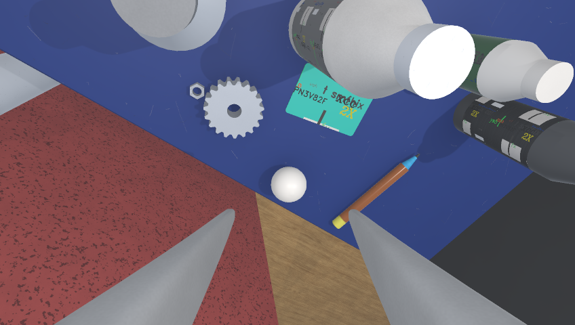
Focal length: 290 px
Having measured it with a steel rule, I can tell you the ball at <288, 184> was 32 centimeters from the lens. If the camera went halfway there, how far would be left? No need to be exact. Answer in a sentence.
That comes to 16 centimeters.
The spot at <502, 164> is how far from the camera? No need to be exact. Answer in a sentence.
That's 42 centimeters.
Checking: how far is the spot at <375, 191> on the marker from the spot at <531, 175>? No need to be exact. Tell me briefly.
40 centimeters
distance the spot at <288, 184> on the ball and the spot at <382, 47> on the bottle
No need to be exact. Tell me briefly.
Straight line: 20 centimeters.
